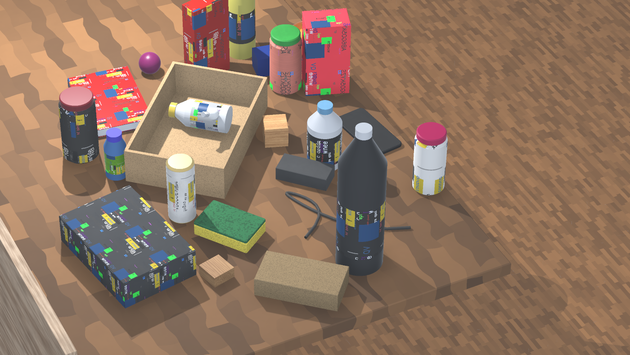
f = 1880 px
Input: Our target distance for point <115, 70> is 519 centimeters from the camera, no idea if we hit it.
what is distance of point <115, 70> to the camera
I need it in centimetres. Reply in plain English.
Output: I'd say 389 centimeters.
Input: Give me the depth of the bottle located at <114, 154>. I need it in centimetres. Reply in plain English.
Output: Roughly 361 centimeters.
